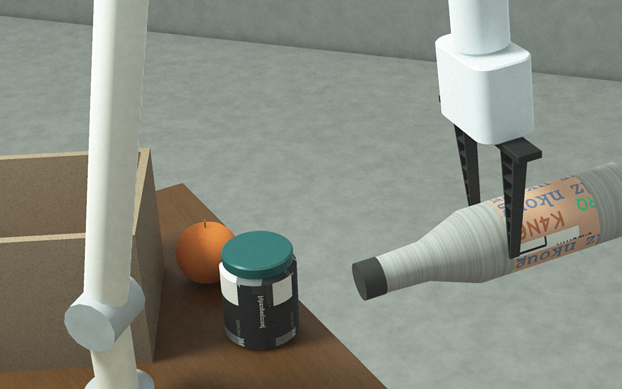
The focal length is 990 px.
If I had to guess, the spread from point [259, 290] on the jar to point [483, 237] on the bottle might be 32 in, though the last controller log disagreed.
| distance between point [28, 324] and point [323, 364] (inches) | 13 |
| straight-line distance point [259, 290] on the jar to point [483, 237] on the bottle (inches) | 15 |
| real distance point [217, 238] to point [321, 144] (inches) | 93 |
